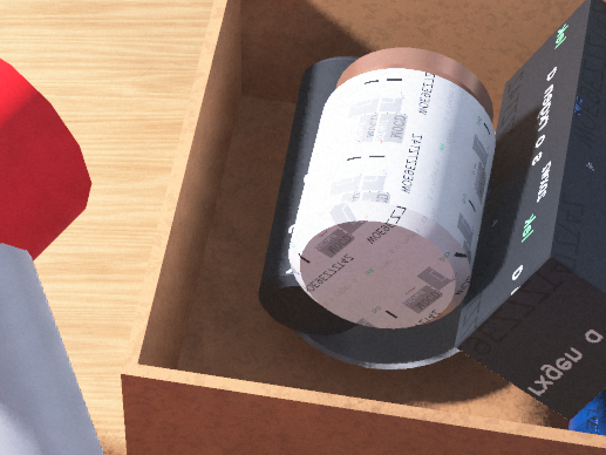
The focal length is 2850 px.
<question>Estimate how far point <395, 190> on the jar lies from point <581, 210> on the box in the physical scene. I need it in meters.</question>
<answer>about 0.08 m</answer>
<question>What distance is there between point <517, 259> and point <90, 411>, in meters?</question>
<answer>about 0.25 m</answer>
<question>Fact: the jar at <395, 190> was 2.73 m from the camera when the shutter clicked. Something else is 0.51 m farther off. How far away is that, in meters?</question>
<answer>3.24 m</answer>
